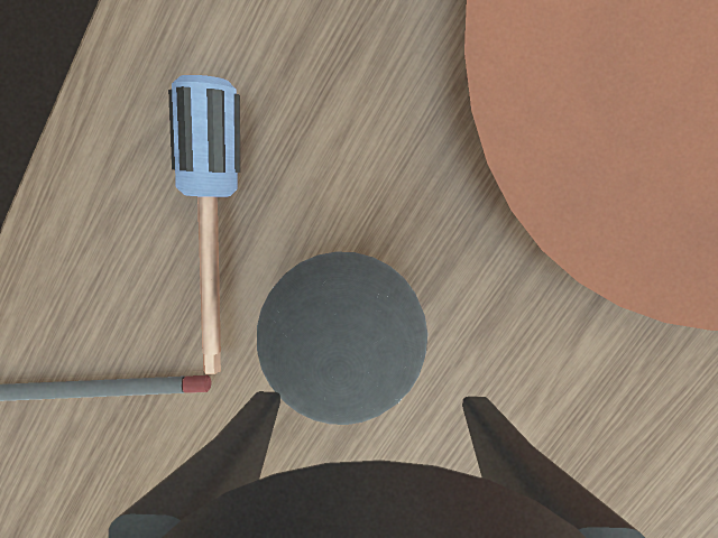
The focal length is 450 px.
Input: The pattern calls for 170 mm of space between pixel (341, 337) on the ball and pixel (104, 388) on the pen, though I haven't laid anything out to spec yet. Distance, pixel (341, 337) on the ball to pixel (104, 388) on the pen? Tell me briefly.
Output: Just about 141 mm.
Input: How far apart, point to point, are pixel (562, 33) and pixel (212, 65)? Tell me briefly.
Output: Straight line: 147 mm.
